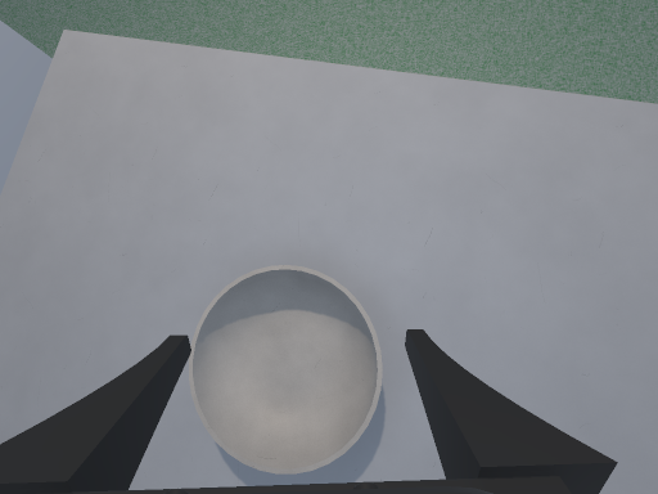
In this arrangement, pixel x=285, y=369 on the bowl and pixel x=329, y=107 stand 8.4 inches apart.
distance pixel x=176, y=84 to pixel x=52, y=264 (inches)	7.7
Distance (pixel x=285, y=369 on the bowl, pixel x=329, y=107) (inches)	8.4
